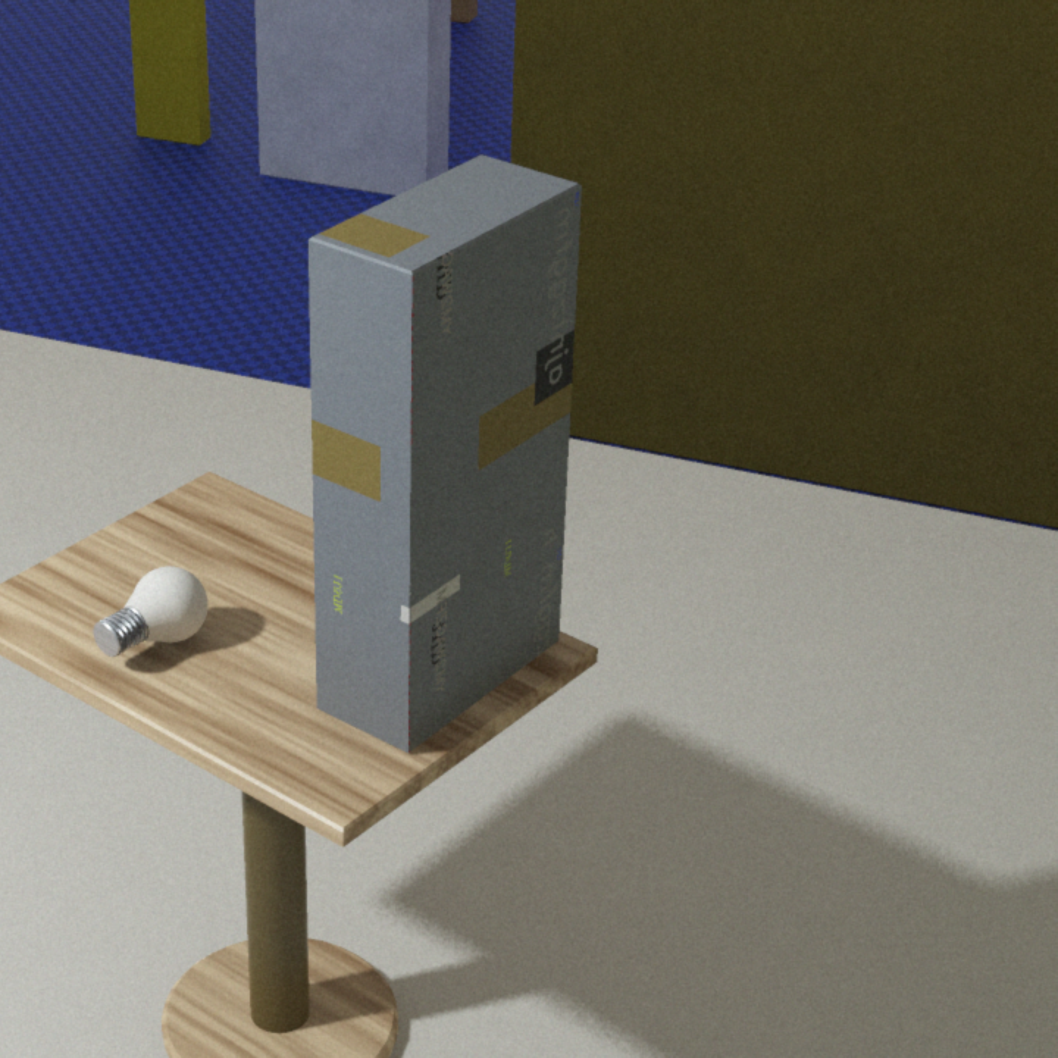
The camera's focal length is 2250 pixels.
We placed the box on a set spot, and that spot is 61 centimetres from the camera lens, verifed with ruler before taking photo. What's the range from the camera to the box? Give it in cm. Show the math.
Distance from the camera = 61.0 cm (from the question)
There's nothing to calculate: the depth is 61.0 cm.
